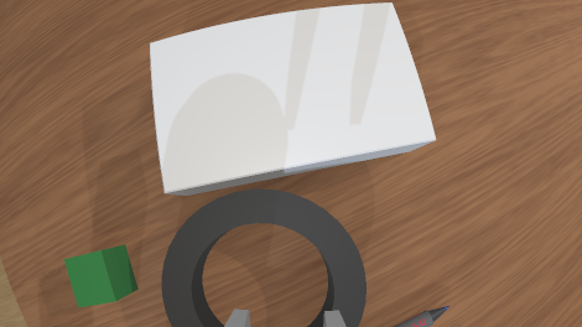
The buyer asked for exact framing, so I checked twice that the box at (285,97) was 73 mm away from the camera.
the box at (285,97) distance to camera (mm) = 73
